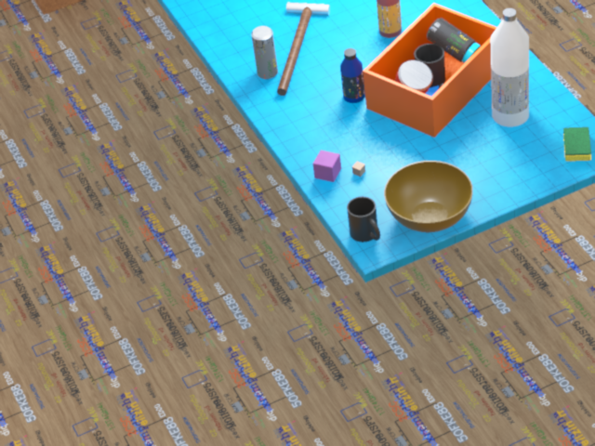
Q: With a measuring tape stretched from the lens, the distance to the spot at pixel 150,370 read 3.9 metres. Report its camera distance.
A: 3.9 metres
